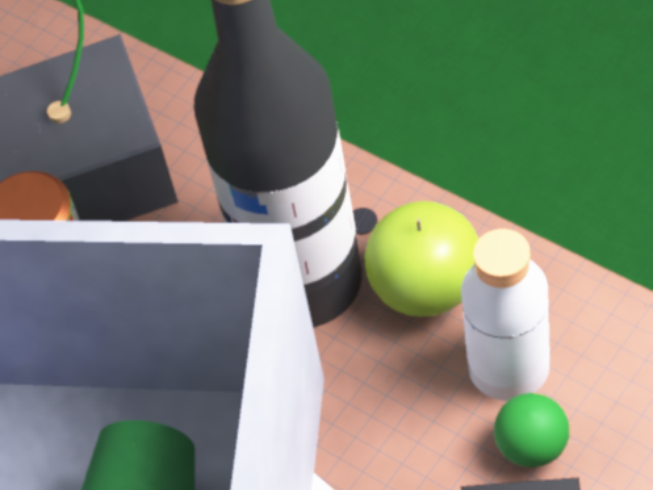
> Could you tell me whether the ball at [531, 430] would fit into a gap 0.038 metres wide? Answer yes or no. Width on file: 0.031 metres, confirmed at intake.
yes
